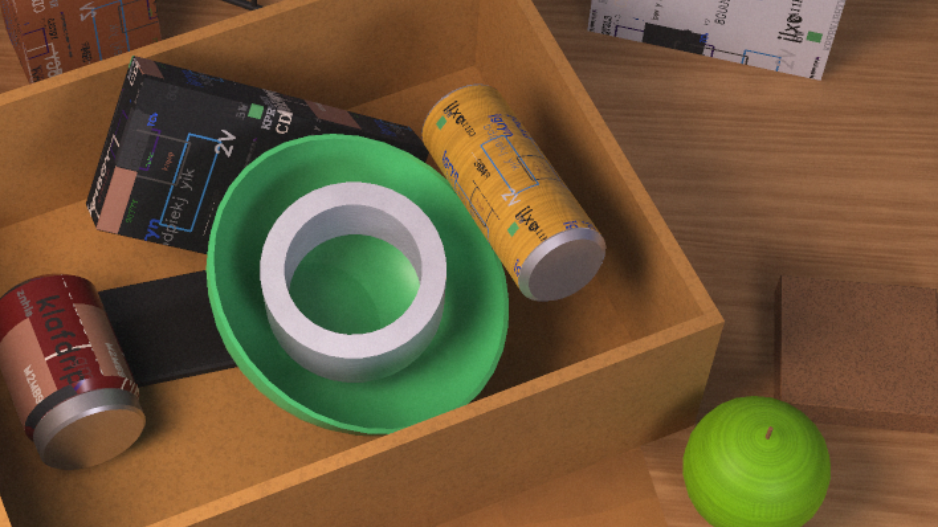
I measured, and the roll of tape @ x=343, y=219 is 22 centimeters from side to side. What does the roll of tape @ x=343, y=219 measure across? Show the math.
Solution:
True size = 22.0 cm (from the question)
So the width is 22.0 cm.
